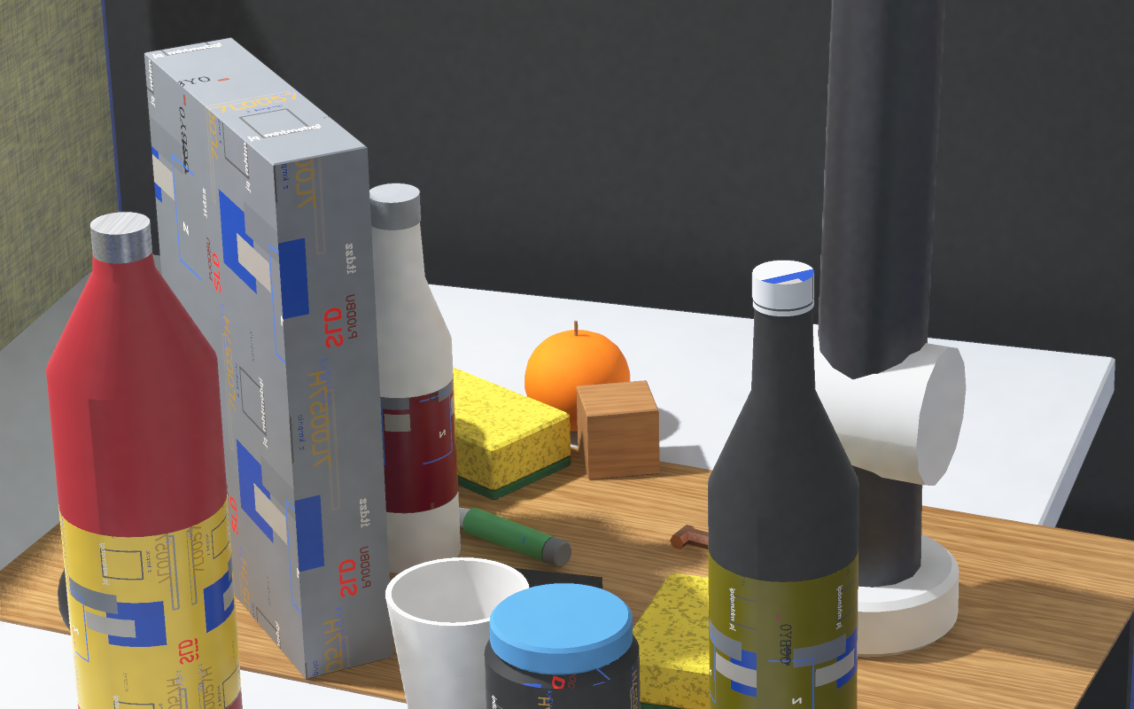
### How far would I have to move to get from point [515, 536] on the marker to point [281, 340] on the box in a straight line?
About 0.27 m.

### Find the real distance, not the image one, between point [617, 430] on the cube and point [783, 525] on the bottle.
About 0.46 m.

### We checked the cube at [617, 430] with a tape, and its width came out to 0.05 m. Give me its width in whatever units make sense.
0.05 m.

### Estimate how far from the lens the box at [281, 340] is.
About 1.83 m.

